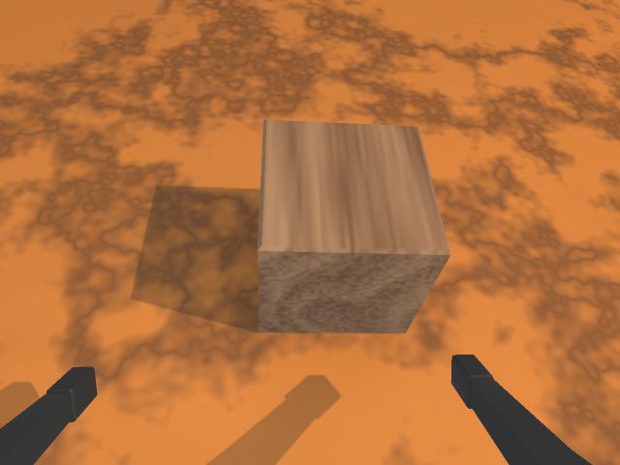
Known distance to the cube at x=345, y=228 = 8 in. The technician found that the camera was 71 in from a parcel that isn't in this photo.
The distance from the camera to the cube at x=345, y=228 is 8 in.
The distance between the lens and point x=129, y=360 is 10 in.
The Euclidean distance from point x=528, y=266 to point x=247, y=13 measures 14 in.
